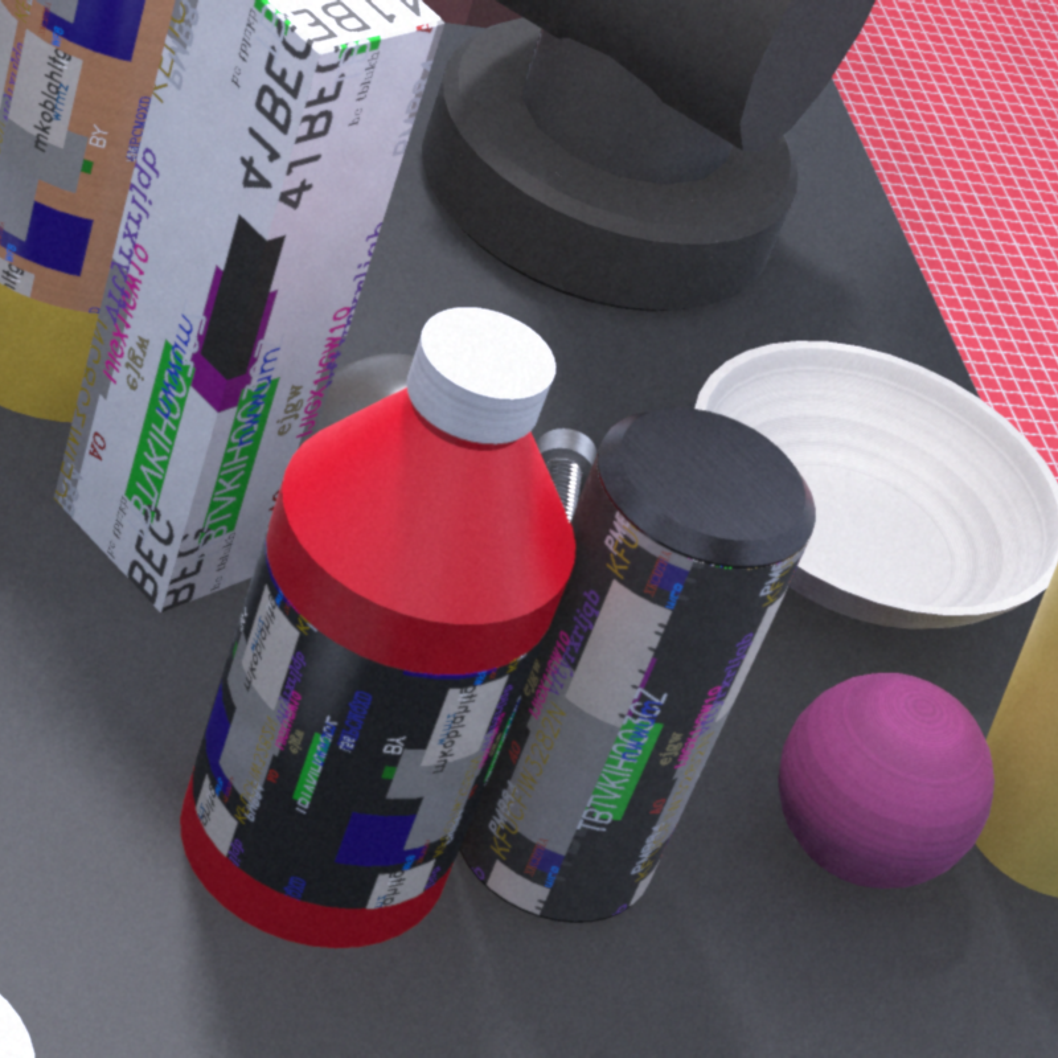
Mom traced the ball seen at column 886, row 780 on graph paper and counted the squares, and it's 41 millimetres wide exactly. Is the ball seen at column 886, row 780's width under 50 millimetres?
yes
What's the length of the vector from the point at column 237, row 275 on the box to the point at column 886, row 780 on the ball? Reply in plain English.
I get 154 millimetres.
